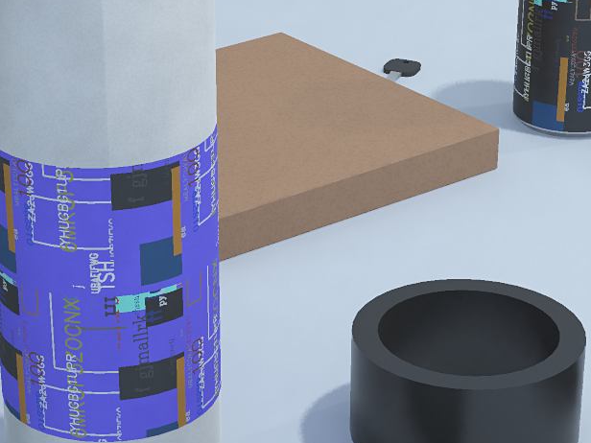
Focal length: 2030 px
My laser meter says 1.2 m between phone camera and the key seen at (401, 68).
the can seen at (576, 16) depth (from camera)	1.08 m.
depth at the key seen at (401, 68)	1.2 m.
